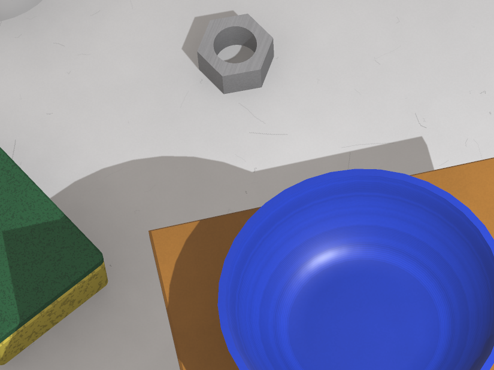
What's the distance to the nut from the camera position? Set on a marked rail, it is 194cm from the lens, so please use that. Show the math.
Depth ≈ 194.0 cm (from the question)
No estimate is needed, so the answer is 194.0 cm.
